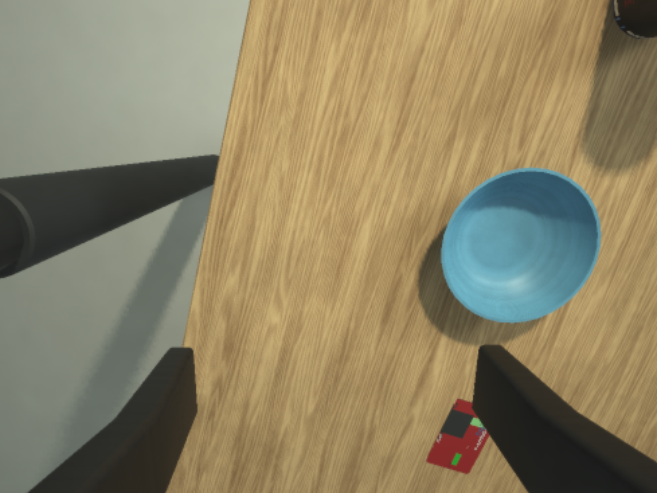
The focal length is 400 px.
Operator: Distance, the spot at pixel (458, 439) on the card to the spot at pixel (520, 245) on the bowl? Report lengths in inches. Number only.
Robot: 8.9
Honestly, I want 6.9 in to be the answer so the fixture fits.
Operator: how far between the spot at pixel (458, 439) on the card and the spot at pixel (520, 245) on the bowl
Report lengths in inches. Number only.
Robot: 8.9
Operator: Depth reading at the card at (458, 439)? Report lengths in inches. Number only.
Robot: 17.7
